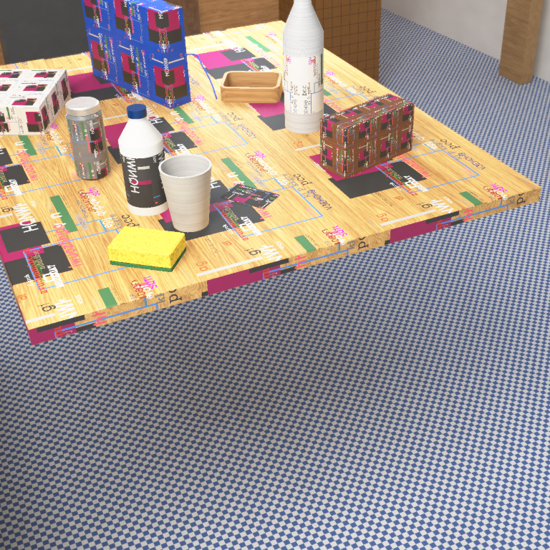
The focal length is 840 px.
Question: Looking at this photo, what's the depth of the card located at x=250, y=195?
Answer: 1.42 meters

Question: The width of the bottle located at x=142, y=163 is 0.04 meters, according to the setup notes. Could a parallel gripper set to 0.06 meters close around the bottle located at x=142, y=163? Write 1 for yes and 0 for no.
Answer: 1

